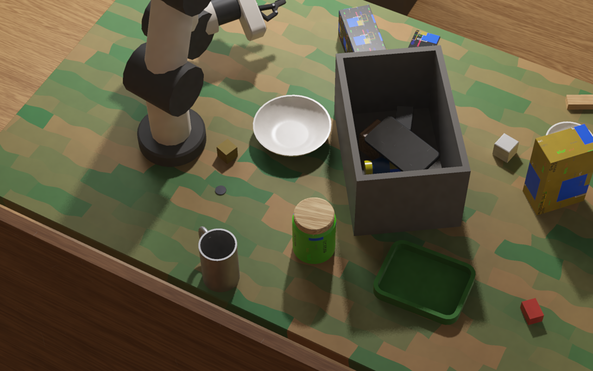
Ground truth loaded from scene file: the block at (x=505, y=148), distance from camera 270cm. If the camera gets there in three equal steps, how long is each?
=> 90cm
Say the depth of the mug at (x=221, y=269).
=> 245cm
